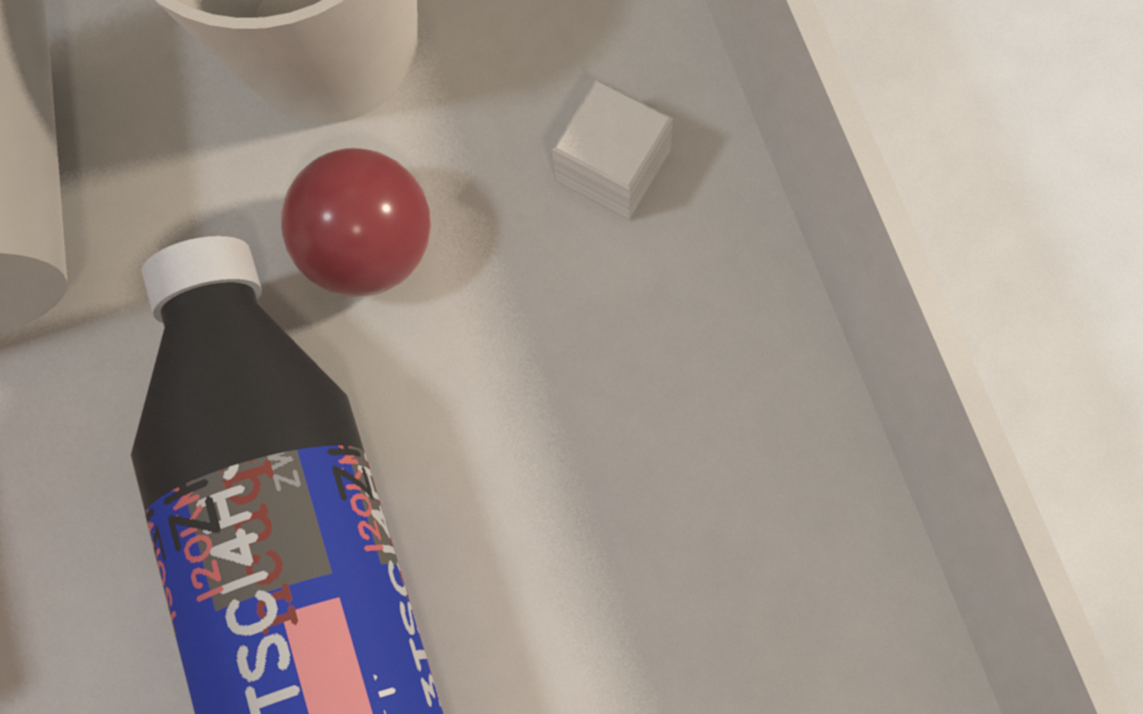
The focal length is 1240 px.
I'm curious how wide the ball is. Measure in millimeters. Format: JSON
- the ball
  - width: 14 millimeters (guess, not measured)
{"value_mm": 41}
